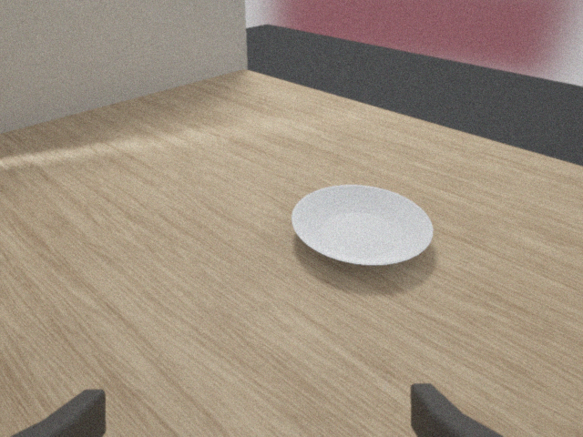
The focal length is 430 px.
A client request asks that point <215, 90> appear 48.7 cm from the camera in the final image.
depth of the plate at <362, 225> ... 53.6 cm
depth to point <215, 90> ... 96.8 cm
